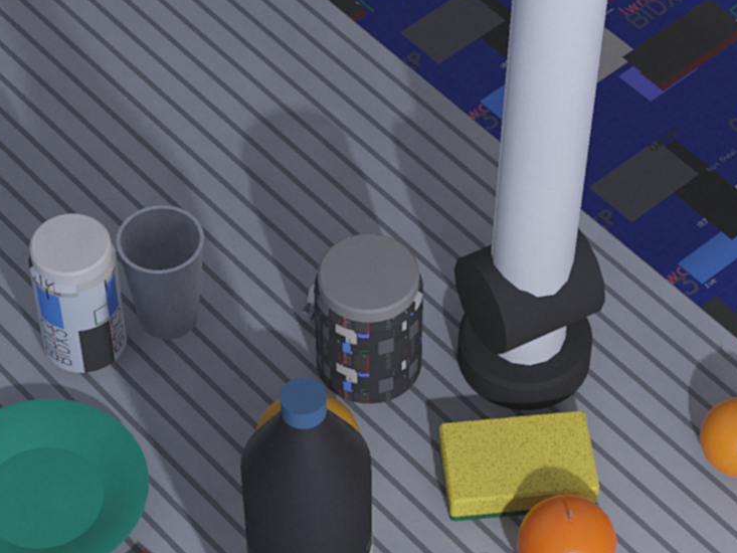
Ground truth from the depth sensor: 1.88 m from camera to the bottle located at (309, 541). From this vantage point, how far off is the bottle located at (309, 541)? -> 1.88 m.
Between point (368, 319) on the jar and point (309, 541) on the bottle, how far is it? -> 0.31 m.
